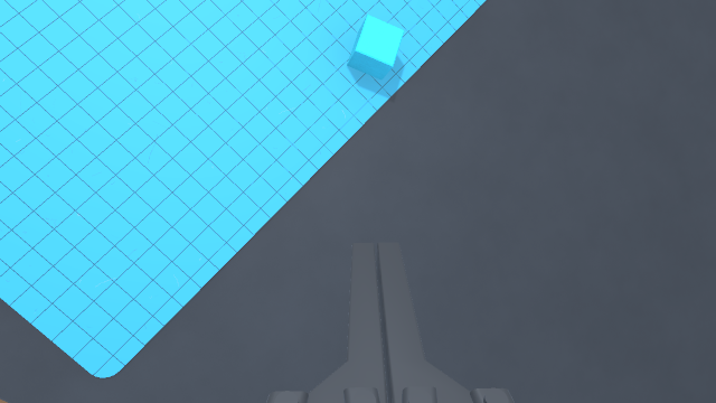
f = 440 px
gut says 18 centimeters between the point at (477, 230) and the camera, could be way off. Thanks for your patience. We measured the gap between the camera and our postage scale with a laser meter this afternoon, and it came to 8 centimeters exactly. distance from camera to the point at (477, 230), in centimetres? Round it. 39 centimeters.
